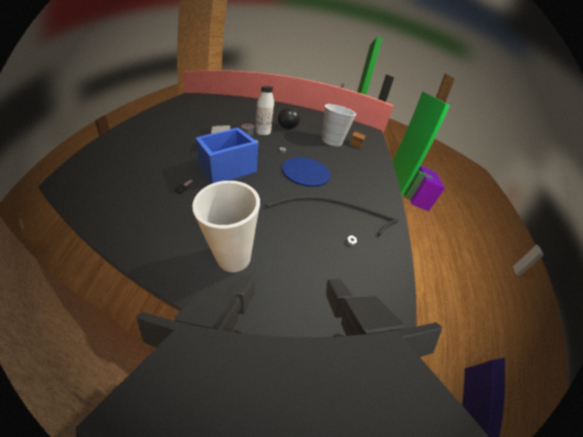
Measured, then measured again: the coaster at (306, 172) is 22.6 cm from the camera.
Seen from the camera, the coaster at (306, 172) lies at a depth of 22.6 cm.
